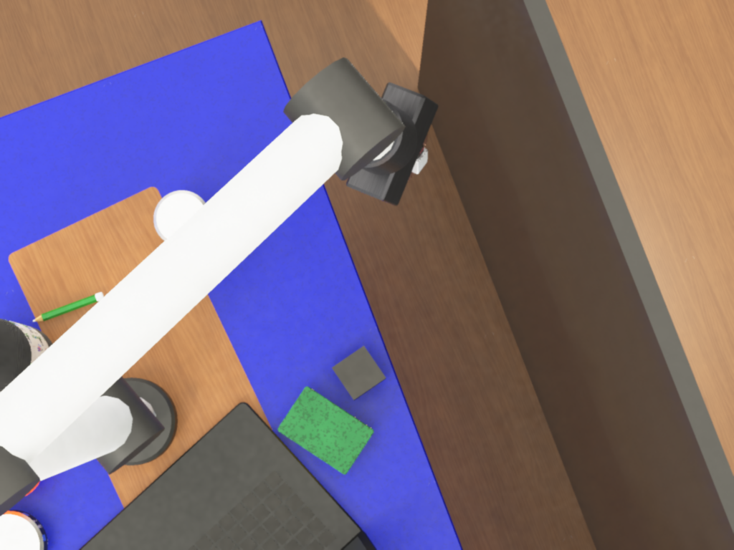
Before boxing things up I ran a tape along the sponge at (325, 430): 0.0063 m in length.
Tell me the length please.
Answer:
It looks closer to 0.1 m, so I'd double-check that 0.0063 m.
